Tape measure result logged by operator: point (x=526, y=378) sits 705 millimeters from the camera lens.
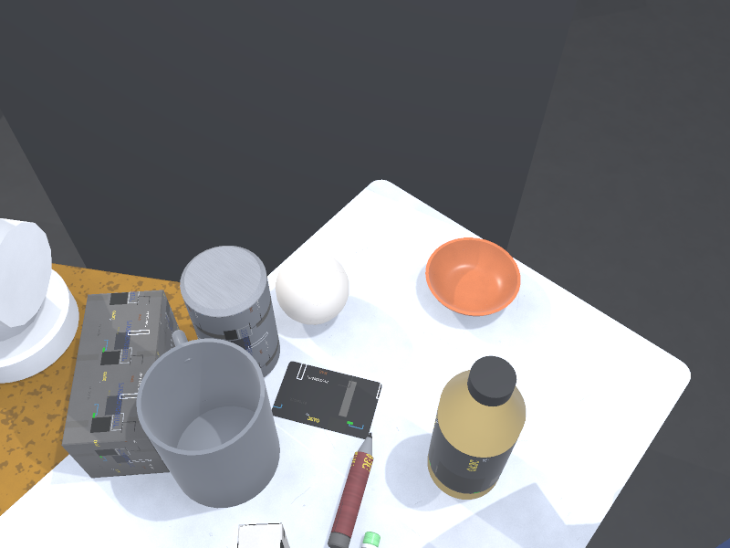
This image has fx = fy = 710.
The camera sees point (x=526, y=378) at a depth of 705 millimeters.
